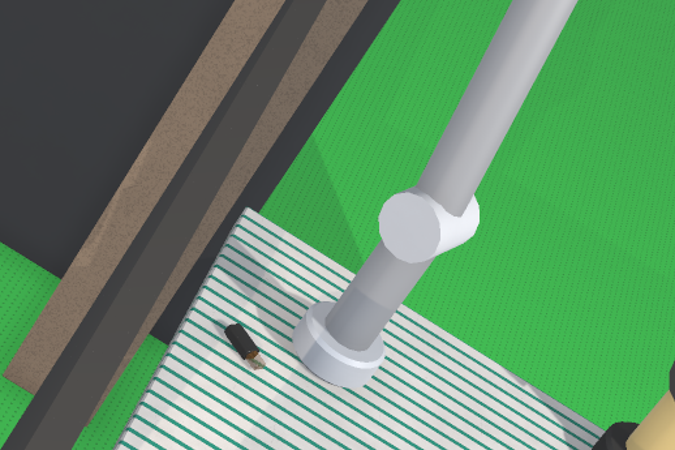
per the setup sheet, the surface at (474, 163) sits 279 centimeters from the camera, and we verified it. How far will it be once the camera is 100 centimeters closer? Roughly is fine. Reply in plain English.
That would be 179 centimeters.
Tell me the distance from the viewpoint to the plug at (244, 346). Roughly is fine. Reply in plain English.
The camera is 290 centimeters from the plug at (244, 346).
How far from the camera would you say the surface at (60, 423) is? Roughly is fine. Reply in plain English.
It's 161 centimeters away.
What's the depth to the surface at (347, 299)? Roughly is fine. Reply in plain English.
The depth is 293 centimeters.
